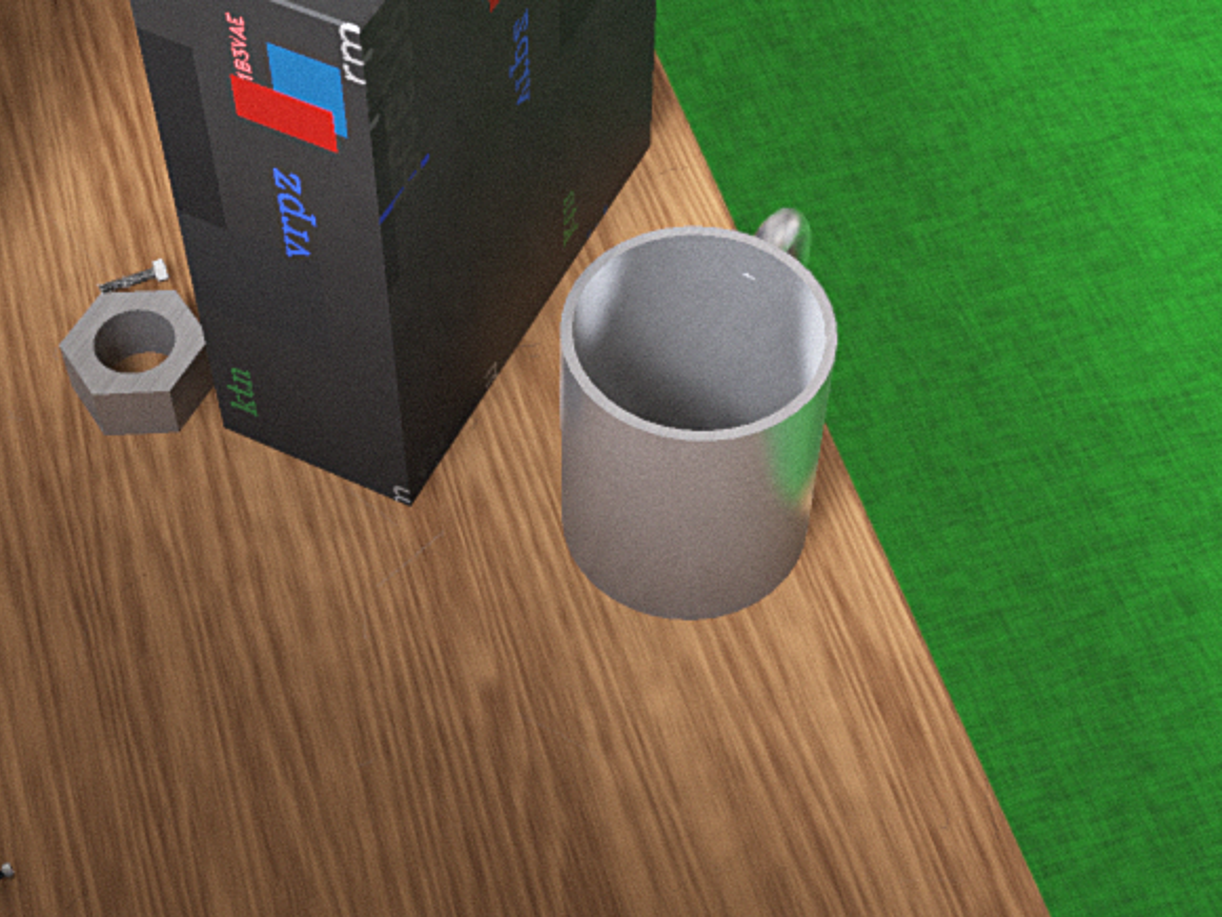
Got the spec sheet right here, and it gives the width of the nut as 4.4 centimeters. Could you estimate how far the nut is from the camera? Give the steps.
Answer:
Real size ≈ 4.4 cm (as stated)
Edges: (67, 366), (207, 359)
Size in the image = √((207 − 67)² + (366 − 359)²) = 140 px
Focal length ≈ 2180 px
Depth = focal length × real size / size in the image = 2180 × 4.4 / 140 = 68.5 cm
